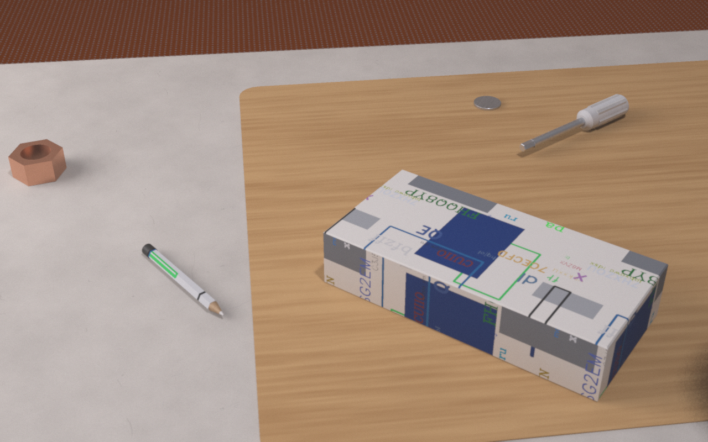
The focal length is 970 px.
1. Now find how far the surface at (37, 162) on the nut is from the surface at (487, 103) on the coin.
34 cm
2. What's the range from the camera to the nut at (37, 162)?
67 cm
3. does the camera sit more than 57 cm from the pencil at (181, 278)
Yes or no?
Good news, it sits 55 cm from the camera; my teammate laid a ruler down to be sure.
no
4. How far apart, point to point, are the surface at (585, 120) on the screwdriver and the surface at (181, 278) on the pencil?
32 cm
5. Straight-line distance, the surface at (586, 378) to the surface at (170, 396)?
20 cm
